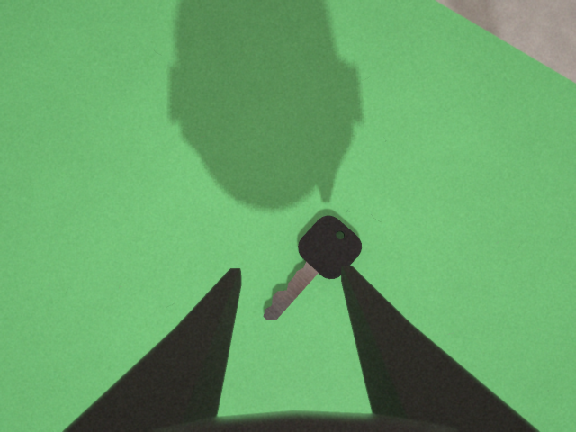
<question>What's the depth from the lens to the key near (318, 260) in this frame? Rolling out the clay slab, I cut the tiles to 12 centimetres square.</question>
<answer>Approximately 14.3 centimetres.</answer>
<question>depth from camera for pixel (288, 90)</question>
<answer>Approximately 16.5 centimetres.</answer>
